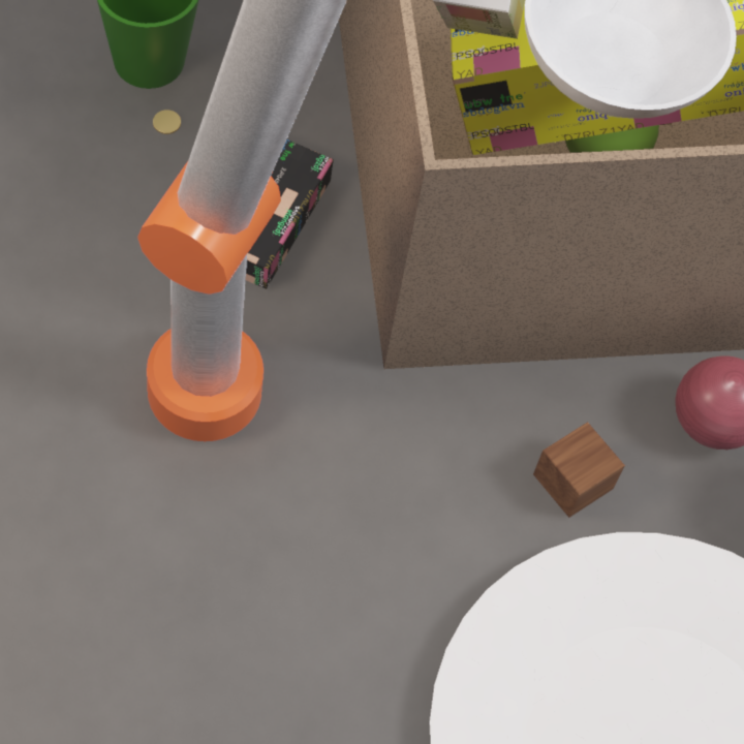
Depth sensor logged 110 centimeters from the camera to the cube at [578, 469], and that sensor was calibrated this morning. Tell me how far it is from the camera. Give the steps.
Distance from the camera = 110.0 cm (your figure)
No estimate is needed, so the answer is 110.0 cm.
